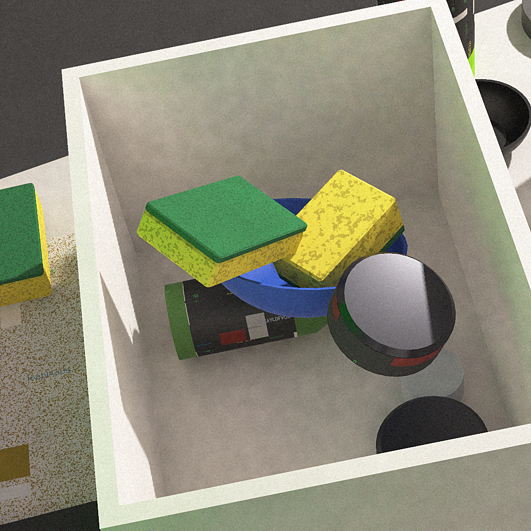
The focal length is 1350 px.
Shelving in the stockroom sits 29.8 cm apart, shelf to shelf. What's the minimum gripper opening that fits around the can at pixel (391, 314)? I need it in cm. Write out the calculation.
Depth ≈ 92.3 cm
Edges: (337, 283), (444, 344)
Size in the image = √((444 - 337)² + (344 - 283)²) = 123 px
Real size = depth · size in the image / focal length = 92.3 · 123 / 1350 = 8.4 cm
